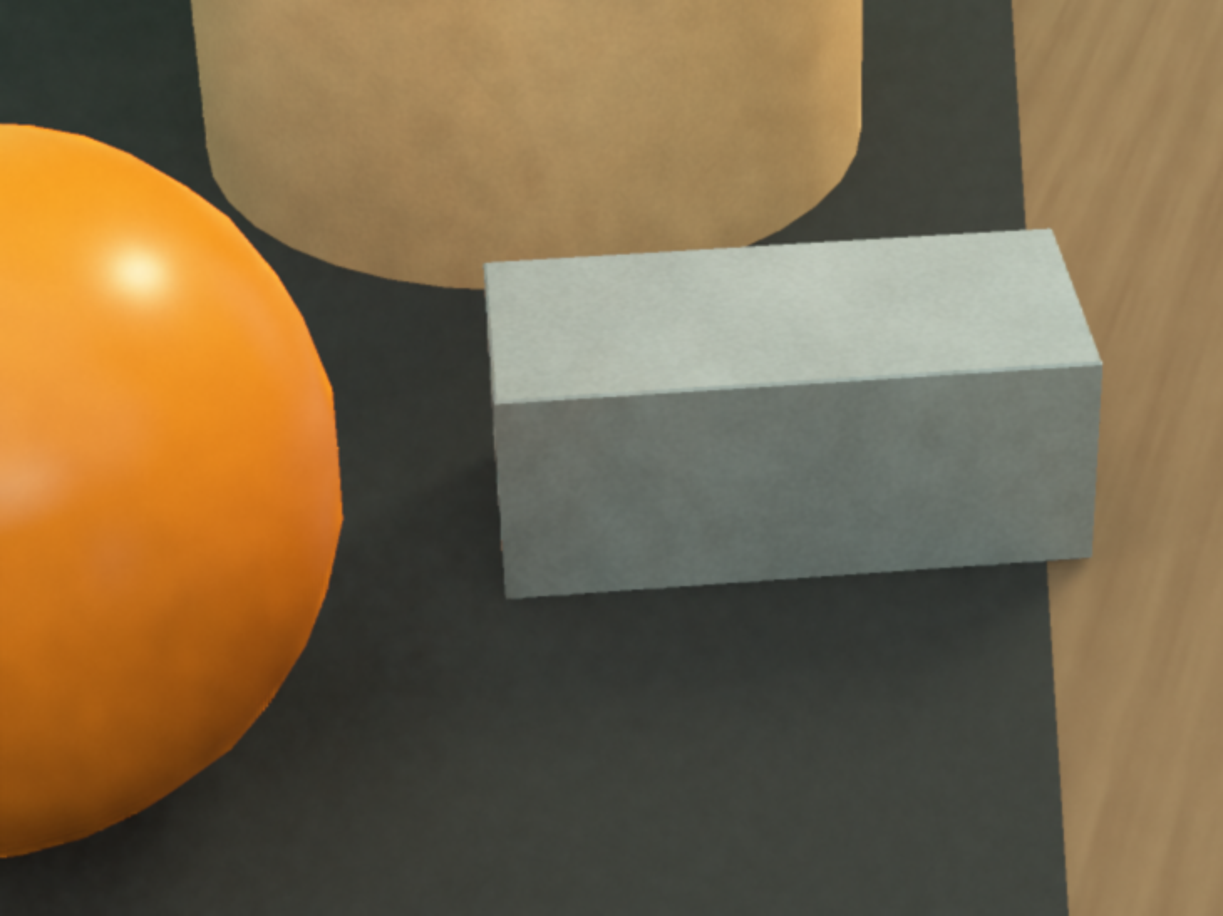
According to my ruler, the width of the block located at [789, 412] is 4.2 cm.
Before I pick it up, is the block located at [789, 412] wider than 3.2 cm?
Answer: Yes.
